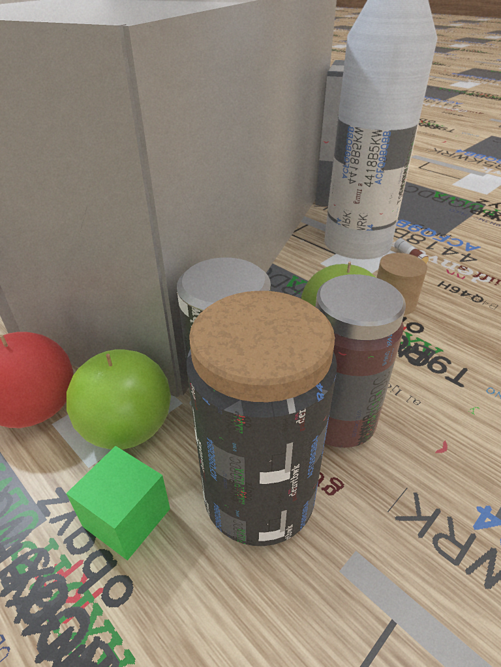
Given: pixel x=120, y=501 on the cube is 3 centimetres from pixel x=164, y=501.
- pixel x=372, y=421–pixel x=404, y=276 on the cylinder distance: 14.5 centimetres
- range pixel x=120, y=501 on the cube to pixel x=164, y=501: 3 centimetres
